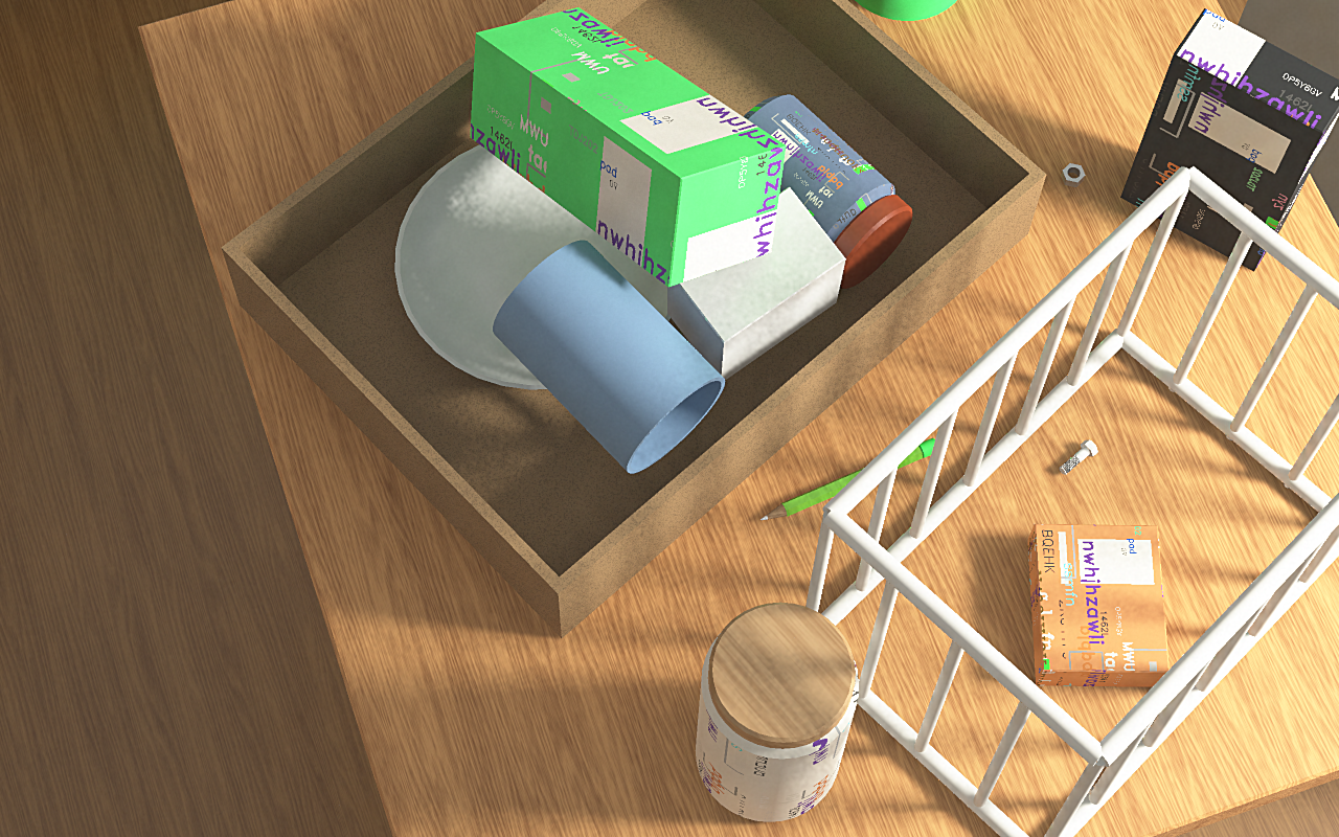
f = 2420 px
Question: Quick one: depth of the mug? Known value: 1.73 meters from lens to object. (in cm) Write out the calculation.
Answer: Distance = 173.0 cm (your figure)
So the depth is 173.0 cm.
